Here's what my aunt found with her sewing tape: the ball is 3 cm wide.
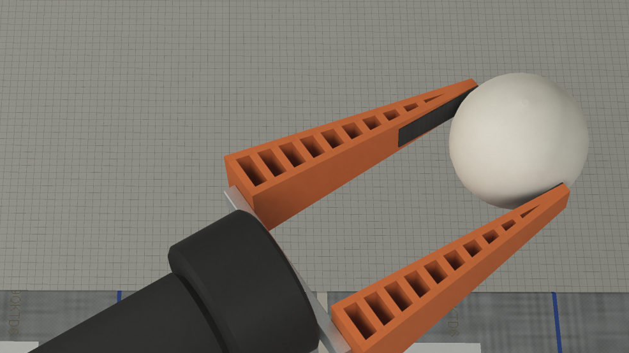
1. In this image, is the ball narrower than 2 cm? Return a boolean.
false
